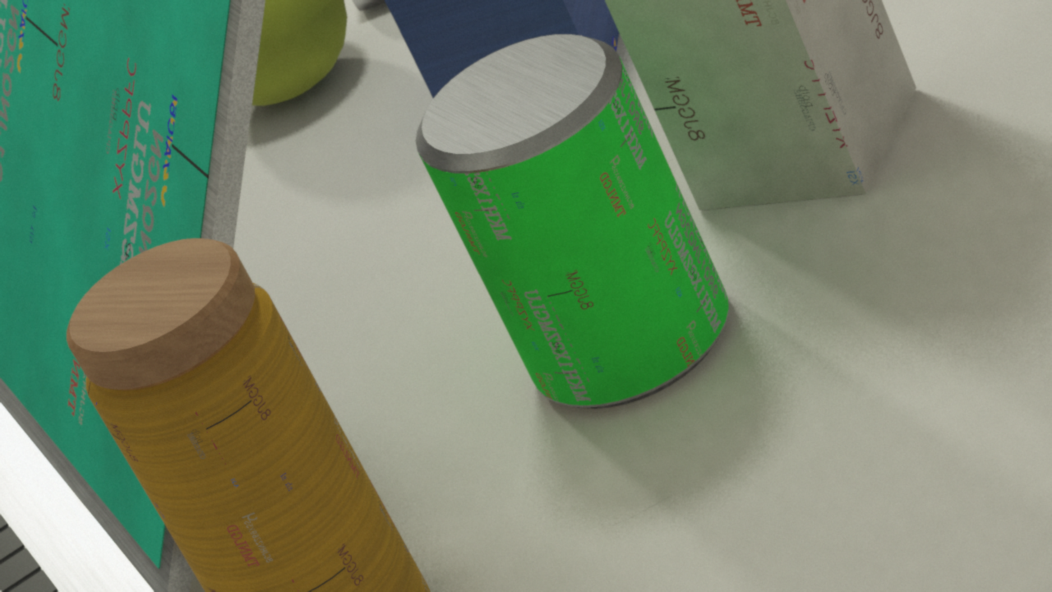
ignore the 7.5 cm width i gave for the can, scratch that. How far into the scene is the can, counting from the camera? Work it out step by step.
Real span ≈ 7.3 cm
Edges: (477, 271), (673, 173)
Span in the image = √((673 - 477)² + (271 - 173)²) = 219 px
Focal length ≈ 3220 px
Depth = focal length · real span / span in the image = 3220 · 7.3 / 219 = 107.3 cm
